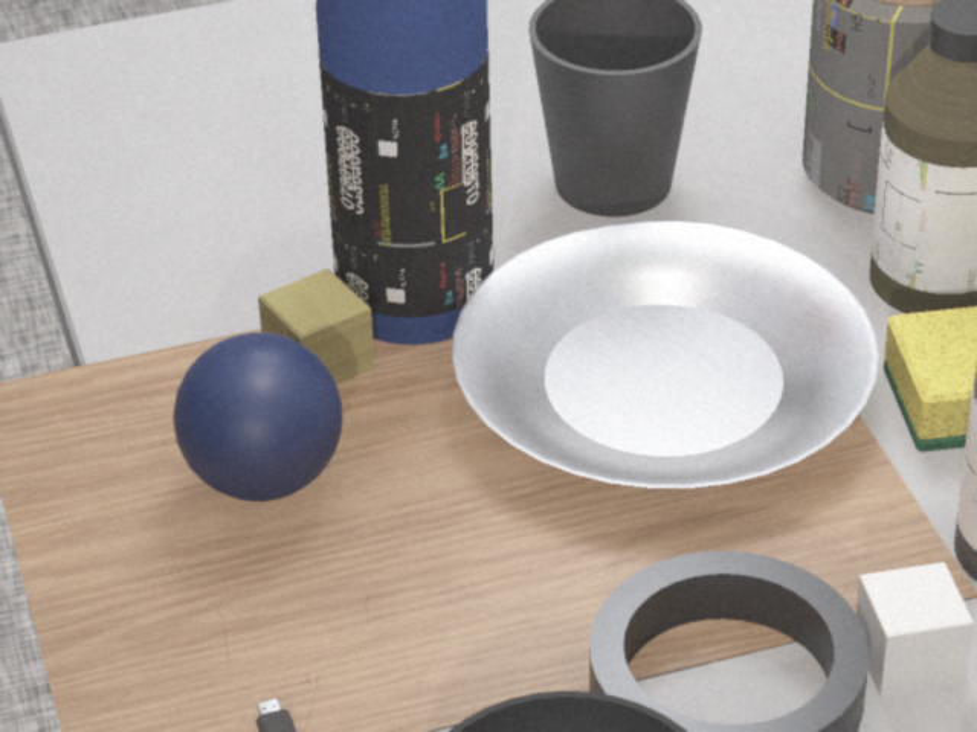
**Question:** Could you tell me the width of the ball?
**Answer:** 6cm

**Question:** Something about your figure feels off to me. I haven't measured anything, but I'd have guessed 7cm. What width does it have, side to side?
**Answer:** 6cm

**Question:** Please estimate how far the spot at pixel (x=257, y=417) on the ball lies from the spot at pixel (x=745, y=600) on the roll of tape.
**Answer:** 20cm

